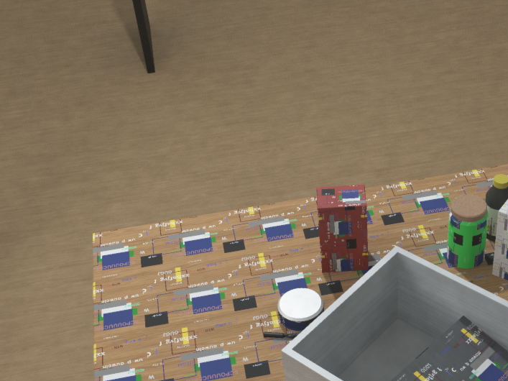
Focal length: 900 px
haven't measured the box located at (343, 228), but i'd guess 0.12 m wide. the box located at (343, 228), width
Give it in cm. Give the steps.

Depth: about 169.1 cm
Opposite edges: (319, 230), (366, 227)
Span in the image = sqrt((366 - 319)^2 + (230 - 227)^2) = 47 px
Physical span = depth * span in the image / focal length = 169.1 * 47 / 900 = 8.8 cm
